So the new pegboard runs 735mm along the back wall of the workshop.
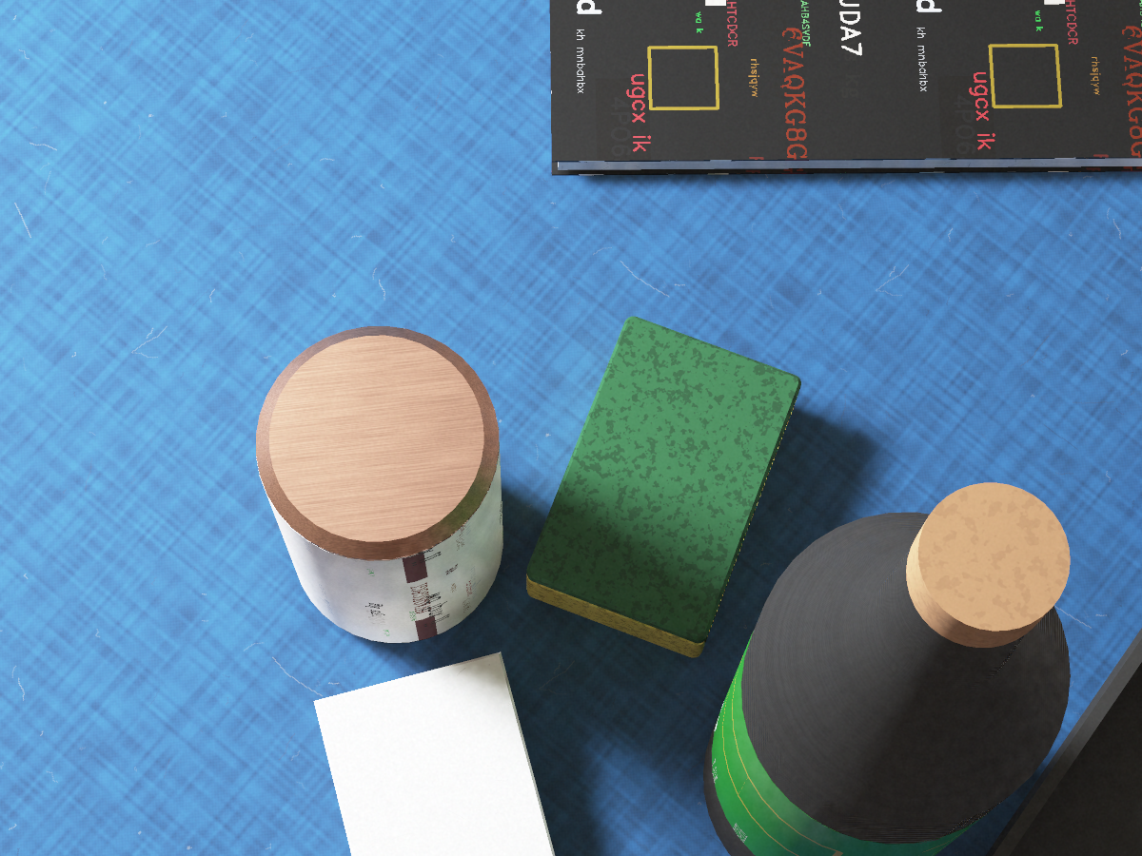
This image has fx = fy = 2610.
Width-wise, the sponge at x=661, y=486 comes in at 58mm.
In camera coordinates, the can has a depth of 701mm.
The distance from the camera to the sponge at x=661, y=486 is 797mm.
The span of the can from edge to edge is 63mm.
